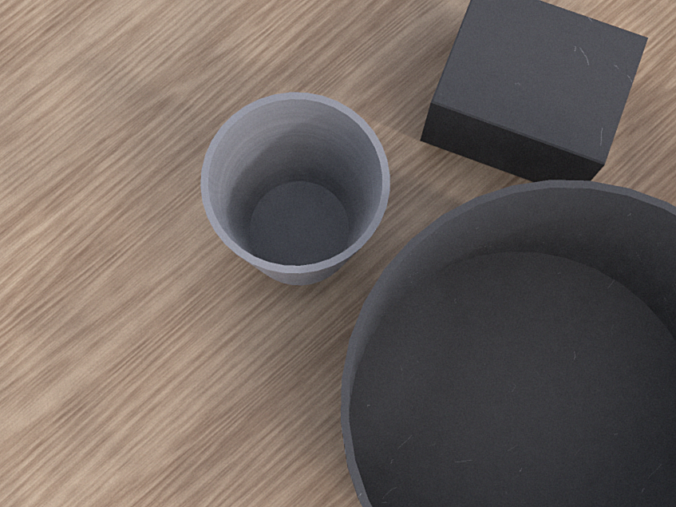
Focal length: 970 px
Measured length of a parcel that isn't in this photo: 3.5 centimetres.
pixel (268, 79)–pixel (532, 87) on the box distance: 13.1 centimetres
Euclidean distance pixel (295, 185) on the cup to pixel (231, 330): 7.5 centimetres
